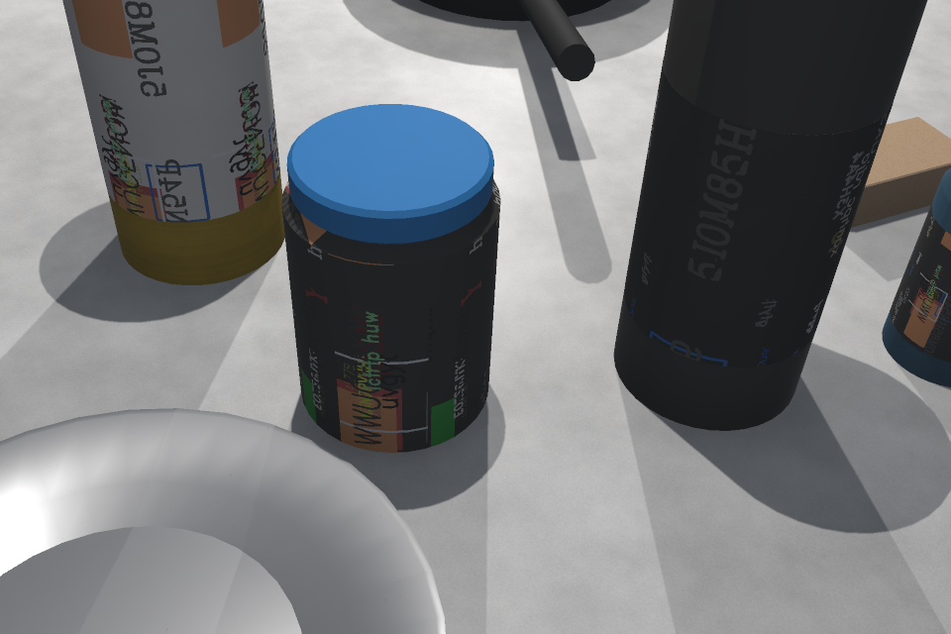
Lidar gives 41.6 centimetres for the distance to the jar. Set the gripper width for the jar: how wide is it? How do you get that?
Distance = 41.6 cm (your figure)
Edges: (288, 271), (495, 284)
Apparent span = √((495 − 288)² + (284 − 271)²) = 207 px
Focal length ≈ 1050 px
True span = distance × apparent span / focal length = 41.6 × 207 / 1050 = 8.2 cm
